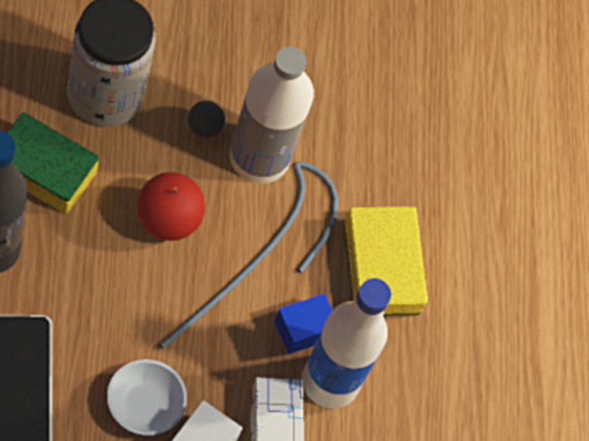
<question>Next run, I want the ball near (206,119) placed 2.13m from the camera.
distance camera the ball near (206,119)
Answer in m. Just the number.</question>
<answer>2.19</answer>
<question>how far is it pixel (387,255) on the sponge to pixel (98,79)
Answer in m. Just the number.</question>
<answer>0.34</answer>
